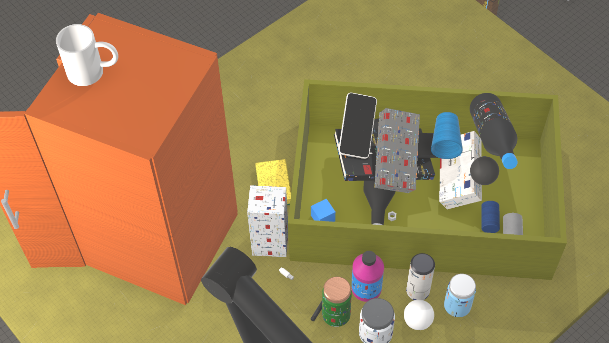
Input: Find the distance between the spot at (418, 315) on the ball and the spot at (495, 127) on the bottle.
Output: about 0.44 metres
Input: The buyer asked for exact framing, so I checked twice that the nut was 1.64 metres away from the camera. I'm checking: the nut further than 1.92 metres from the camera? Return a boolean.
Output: false
